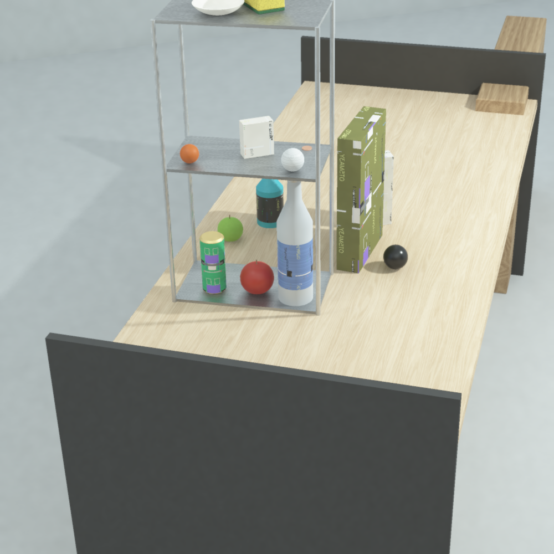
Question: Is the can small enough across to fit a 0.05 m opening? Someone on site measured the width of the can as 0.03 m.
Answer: Yes.

